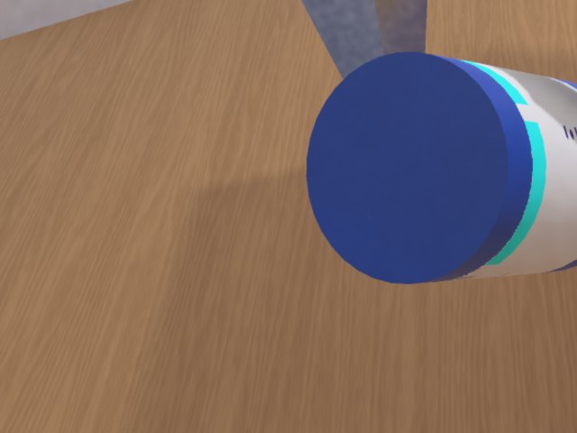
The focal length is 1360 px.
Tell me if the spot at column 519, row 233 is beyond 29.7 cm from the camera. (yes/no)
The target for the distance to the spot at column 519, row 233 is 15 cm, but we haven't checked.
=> yes
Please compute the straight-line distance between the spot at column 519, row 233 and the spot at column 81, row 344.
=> 206.3 cm
